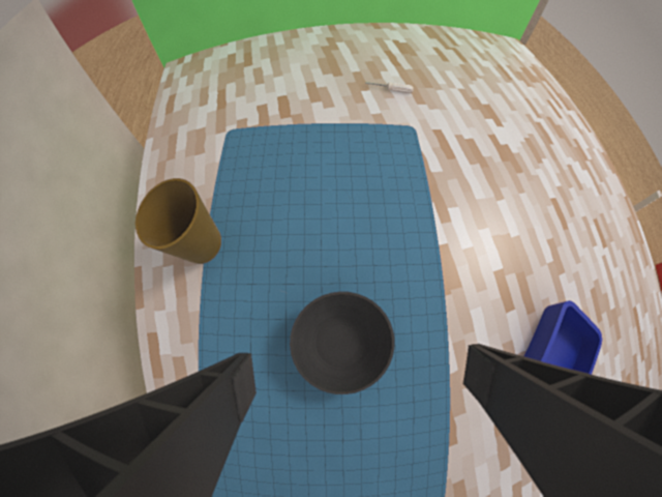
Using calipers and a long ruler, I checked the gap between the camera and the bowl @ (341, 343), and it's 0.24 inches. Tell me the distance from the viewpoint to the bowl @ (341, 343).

0.24 inches can't be right. It looks like about 12.5 inches.

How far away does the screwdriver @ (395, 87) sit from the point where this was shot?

Around 17.5 inches.

